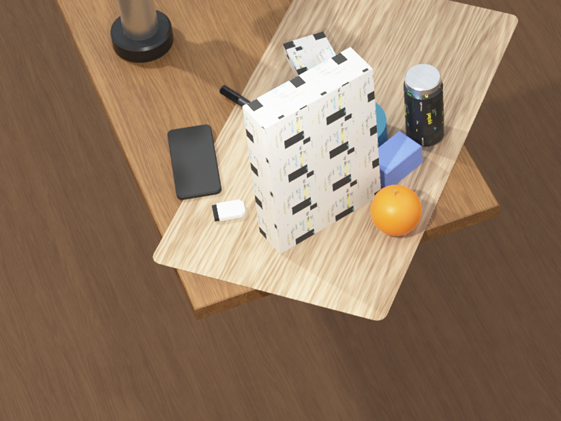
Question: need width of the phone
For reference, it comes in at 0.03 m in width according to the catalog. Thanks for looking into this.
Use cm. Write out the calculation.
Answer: Actual span ≈ 3.0 cm, as given
So the width is 3.0 cm.
